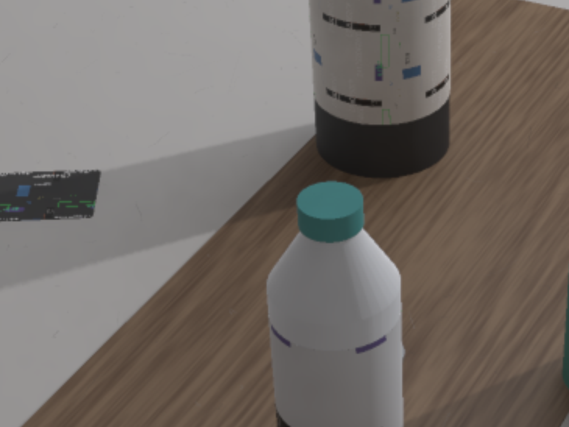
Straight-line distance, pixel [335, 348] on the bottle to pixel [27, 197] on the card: 35 centimeters.
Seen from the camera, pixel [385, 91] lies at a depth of 97 centimeters.
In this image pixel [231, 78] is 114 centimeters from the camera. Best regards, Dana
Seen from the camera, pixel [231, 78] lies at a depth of 114 centimeters.
